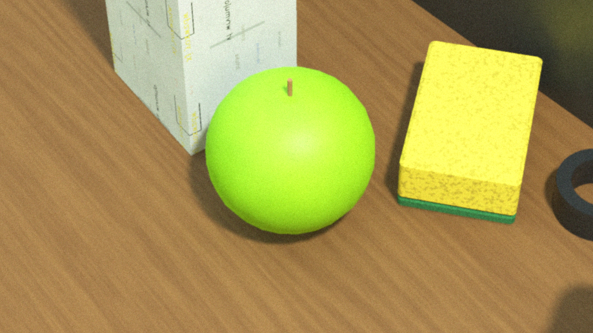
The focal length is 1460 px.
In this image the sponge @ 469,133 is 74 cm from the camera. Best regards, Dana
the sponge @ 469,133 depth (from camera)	74 cm.
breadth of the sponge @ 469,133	6 cm.
